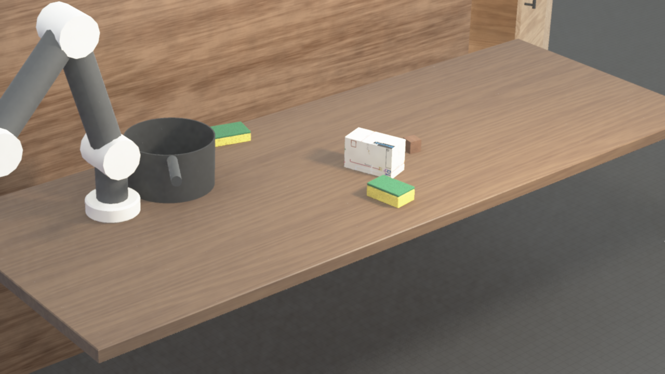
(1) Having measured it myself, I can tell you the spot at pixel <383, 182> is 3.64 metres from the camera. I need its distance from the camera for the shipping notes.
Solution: 3.64 metres
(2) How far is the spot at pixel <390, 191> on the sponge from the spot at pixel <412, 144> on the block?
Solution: 0.31 metres
